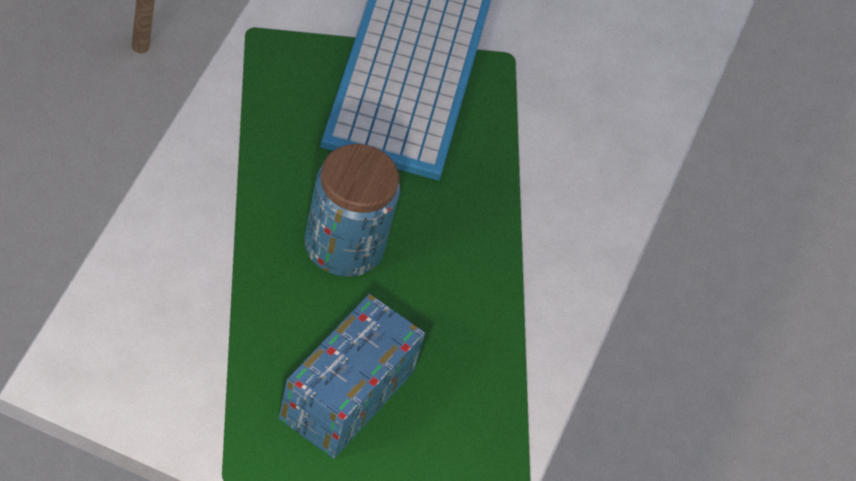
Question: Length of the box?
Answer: 0.15 m

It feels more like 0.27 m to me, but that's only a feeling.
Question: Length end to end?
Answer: 0.15 m

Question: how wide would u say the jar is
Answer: 0.08 m

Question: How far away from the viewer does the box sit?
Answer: 2.32 m

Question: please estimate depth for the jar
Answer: 2.39 m

